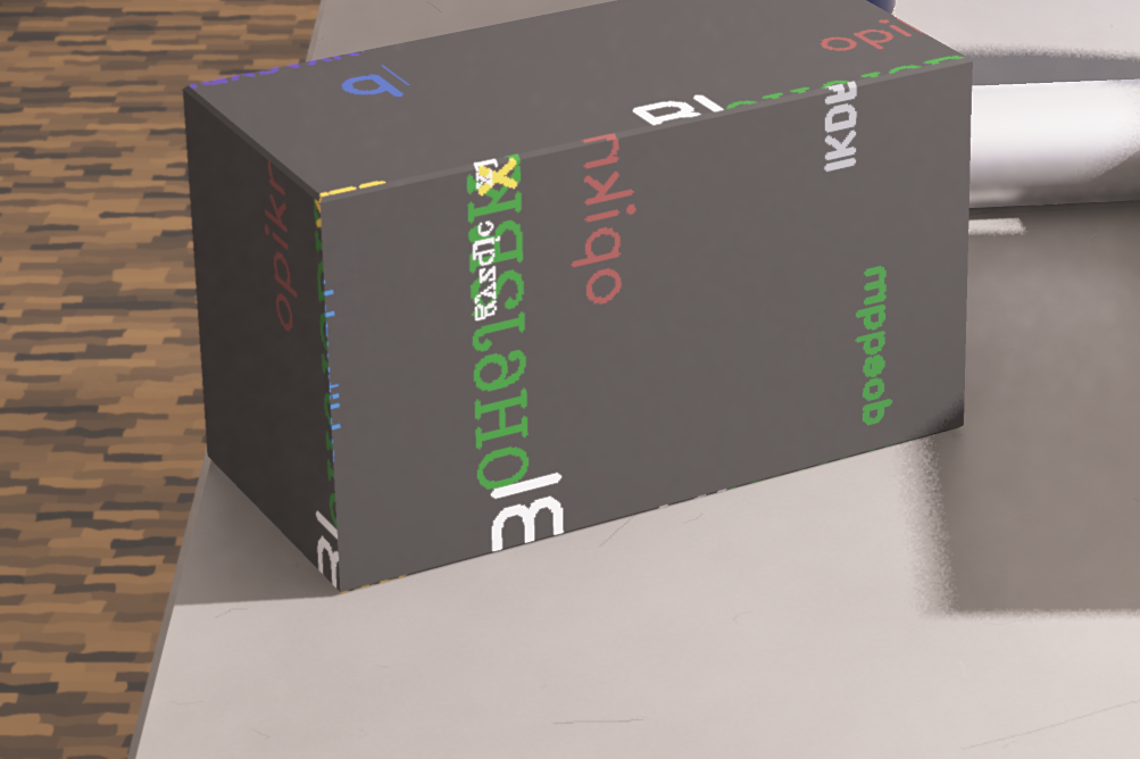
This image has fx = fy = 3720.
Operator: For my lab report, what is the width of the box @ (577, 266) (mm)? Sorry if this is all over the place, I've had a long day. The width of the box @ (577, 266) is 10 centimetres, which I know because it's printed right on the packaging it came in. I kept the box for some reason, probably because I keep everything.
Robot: 100 millimetres.
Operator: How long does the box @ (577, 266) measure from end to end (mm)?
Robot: About 151 millimetres.
